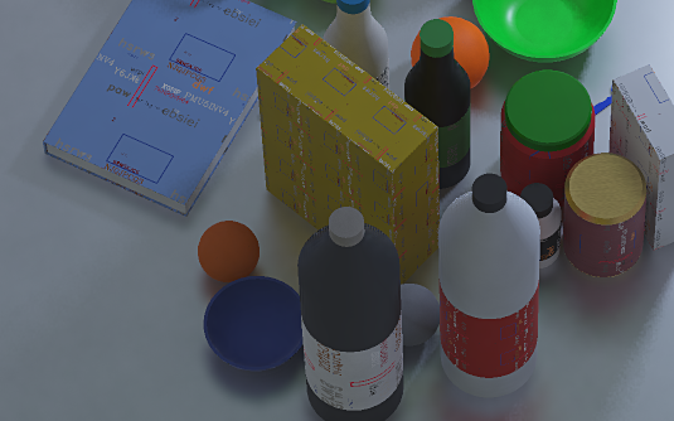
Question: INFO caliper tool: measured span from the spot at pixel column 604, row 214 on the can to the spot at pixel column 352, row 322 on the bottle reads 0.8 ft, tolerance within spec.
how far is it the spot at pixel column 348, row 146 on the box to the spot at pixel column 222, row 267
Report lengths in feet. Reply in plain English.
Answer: It comes to 0.6 ft.

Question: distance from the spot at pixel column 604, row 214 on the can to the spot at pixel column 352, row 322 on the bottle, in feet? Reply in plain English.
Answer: It comes to 0.8 ft.

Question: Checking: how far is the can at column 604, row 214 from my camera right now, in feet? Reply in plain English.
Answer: Depth: 10.8 ft.

